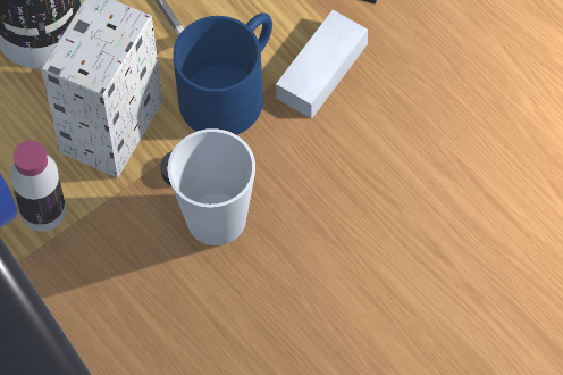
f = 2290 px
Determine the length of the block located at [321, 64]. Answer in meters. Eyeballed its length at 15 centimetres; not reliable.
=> ~0.11 meters
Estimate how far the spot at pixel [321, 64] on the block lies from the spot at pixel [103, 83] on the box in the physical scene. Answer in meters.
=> ~0.26 meters
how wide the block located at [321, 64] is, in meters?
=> ~0.05 meters
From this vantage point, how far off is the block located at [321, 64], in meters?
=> ~2.22 meters
